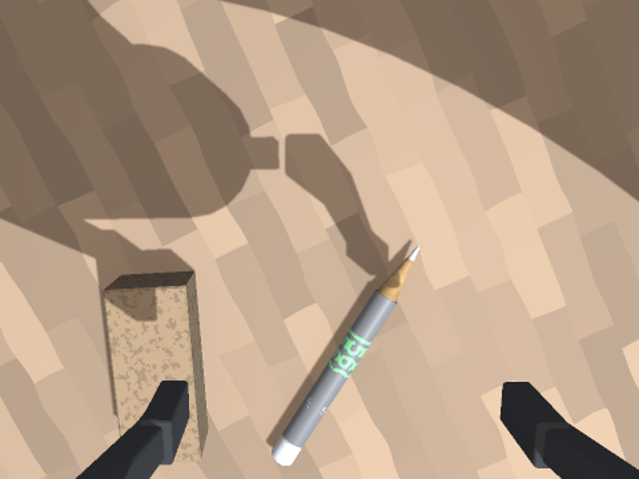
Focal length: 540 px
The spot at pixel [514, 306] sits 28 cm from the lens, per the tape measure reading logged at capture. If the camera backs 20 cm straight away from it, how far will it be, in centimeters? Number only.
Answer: 48
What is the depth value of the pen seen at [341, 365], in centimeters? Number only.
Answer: 26.5
